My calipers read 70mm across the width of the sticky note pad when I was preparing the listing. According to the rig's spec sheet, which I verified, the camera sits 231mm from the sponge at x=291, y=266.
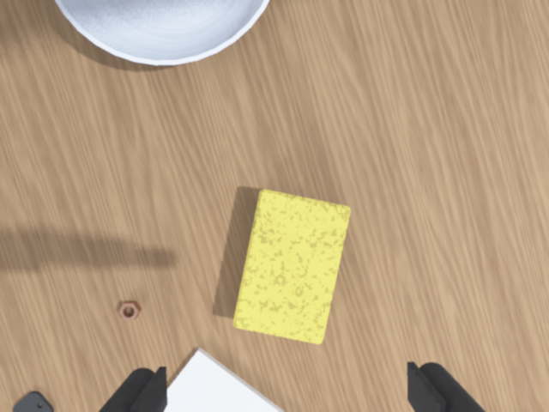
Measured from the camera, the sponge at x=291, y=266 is 231mm away.
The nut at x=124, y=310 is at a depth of 253mm.
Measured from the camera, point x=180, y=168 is 252mm away.
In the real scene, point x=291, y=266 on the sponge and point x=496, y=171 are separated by 155mm, point to point.
